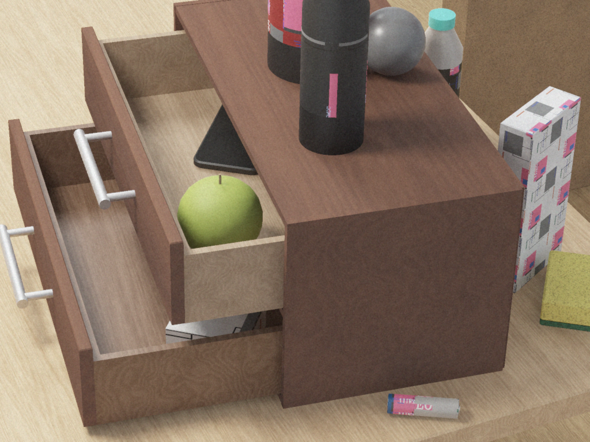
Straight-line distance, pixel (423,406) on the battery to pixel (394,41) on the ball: 35 centimetres.
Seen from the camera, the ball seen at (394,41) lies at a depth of 167 centimetres.
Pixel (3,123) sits 202 centimetres from the camera.
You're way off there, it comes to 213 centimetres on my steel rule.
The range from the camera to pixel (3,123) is 213 centimetres.
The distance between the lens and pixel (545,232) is 187 centimetres.
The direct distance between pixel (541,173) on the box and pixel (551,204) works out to 6 centimetres.
